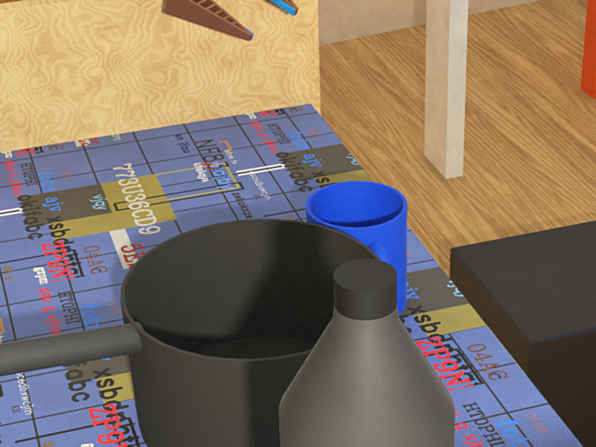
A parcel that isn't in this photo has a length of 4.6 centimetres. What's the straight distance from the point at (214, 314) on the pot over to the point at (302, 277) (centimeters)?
~8 centimetres

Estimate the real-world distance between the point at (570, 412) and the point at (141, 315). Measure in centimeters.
~135 centimetres

